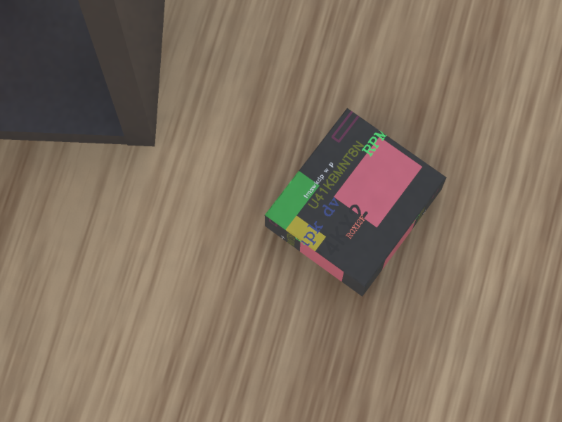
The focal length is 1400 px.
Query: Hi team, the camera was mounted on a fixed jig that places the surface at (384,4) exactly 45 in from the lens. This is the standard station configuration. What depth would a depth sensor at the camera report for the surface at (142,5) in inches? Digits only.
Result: 38.7
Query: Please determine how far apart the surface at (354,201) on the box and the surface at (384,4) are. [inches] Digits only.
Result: 7.2
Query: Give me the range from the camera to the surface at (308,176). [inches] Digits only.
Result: 42
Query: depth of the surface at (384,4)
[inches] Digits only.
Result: 45
